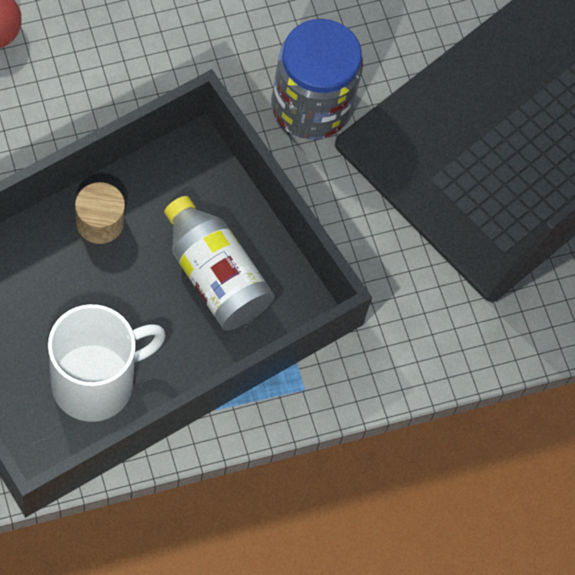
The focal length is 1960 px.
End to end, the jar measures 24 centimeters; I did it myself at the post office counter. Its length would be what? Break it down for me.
Physical size = 24.0 cm, as given
No estimate is needed, so the answer is 24.0 cm.
